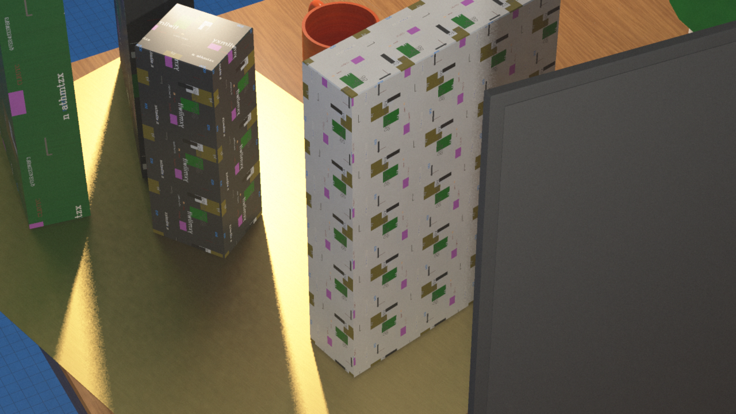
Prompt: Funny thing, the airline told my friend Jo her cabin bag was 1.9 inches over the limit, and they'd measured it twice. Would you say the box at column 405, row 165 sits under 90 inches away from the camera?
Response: yes

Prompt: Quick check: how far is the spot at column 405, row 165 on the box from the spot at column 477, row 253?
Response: 12.7 inches

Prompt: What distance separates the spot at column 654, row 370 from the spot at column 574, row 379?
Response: 2.5 inches

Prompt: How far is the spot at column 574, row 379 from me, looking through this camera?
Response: 50 inches

